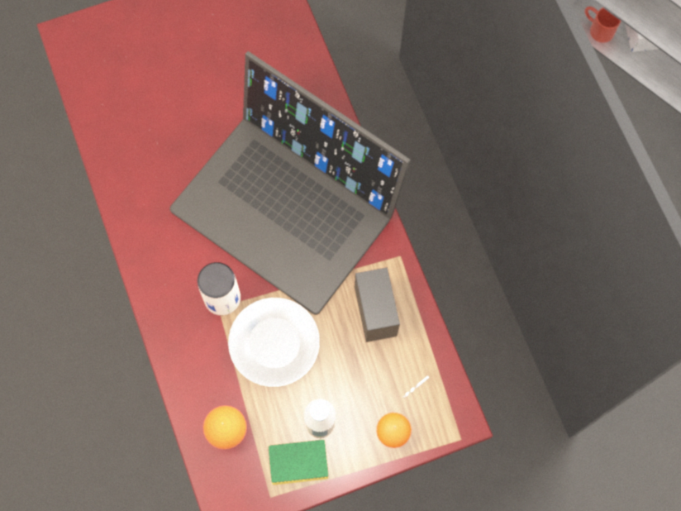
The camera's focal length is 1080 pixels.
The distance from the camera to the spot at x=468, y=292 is 2.74 m.
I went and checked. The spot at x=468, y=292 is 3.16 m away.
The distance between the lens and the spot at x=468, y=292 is 3.16 m.
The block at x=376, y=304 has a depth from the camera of 2.19 m.
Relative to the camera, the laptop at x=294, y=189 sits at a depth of 2.36 m.
